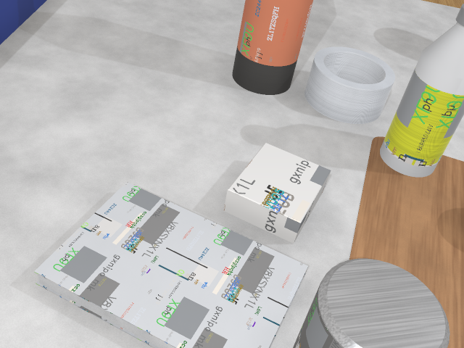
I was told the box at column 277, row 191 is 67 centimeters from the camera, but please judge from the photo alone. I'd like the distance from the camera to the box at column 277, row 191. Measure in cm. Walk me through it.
Real span ≈ 7.3 cm
Edge pixels: (241, 173), (313, 207)
Span in pixels = √((313 − 241)² + (207 − 173)²) = 80 px
Focal length ≈ 530 px
Depth = focal length × real span / span in pixels = 530 × 7.3 / 80 = 48.4 cm
